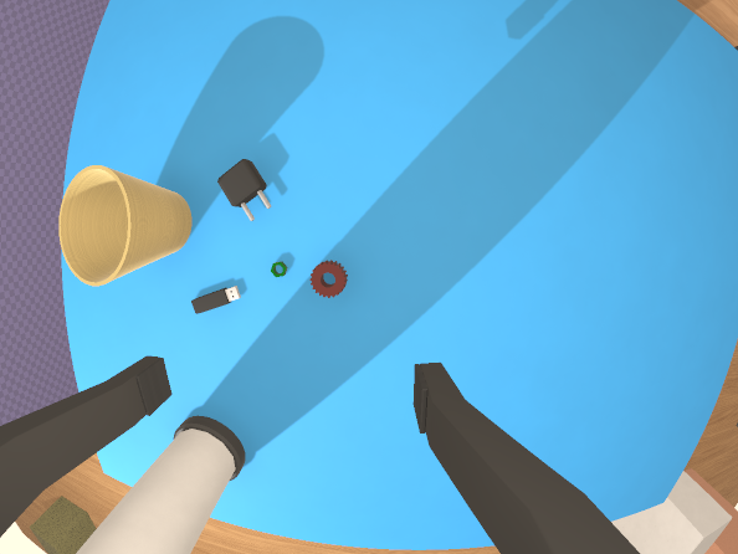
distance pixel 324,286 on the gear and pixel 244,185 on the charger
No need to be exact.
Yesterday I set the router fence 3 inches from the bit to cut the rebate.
4 inches.
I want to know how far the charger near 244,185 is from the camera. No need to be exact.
10 inches.
